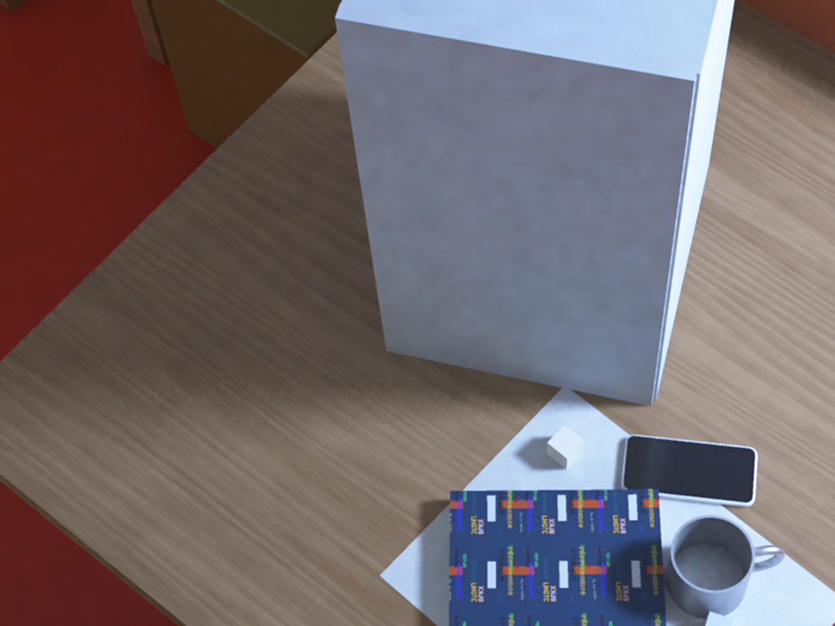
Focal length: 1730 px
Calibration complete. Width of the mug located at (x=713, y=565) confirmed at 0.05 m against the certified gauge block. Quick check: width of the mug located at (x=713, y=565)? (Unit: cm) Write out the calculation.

Actual span = 5.0 cm (as stated)
Answer: 5.0 cm
